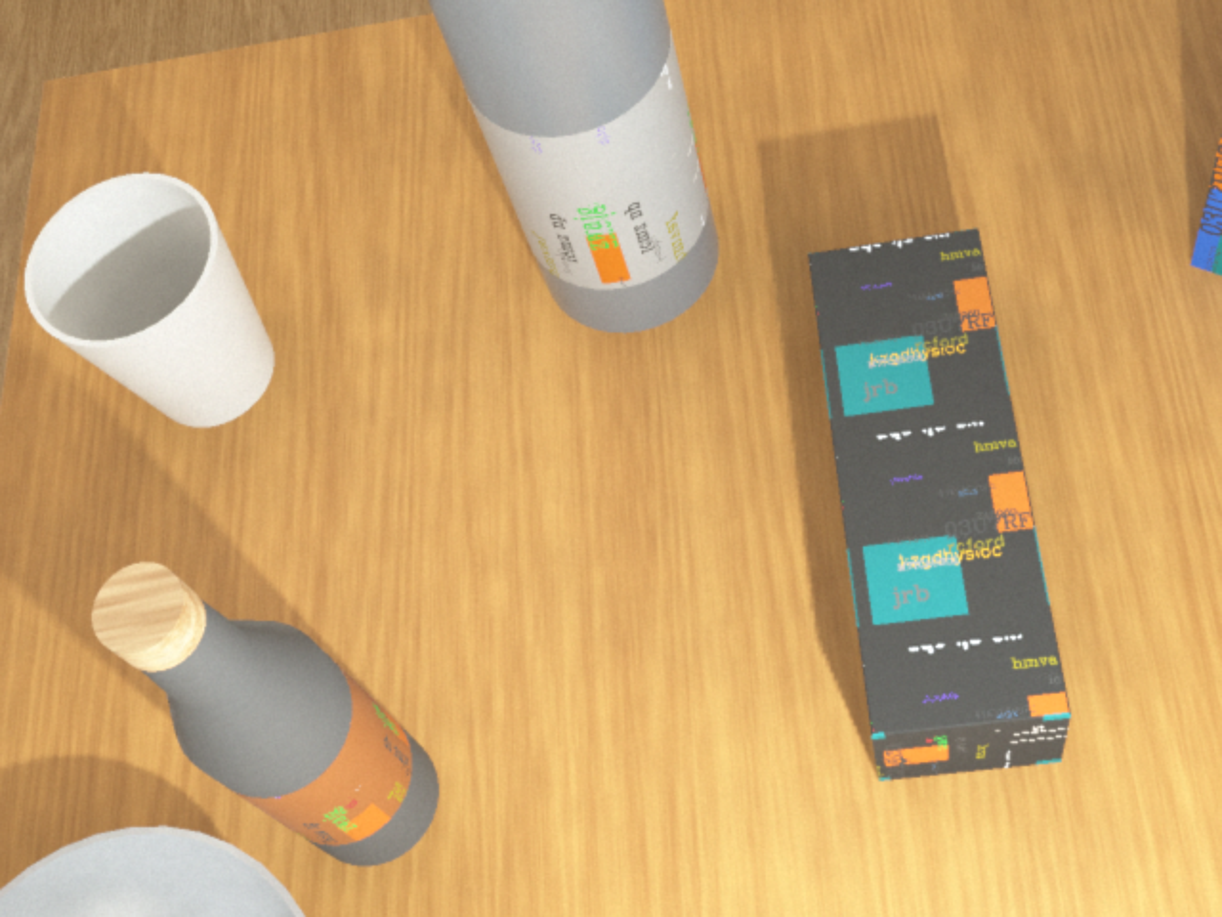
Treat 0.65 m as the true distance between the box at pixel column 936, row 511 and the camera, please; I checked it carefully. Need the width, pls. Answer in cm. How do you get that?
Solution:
Depth = 65.0 cm (given)
Endpoints: (844, 521), (1028, 493)
Span in the image = sqrt((1028 - 844)**2 + (521 - 493)**2) = 186 px
Focal length ~ 1640 px
Actual span = depth * span in the image / focal length = 65.0 * 186 / 1640 = 7.4 cm
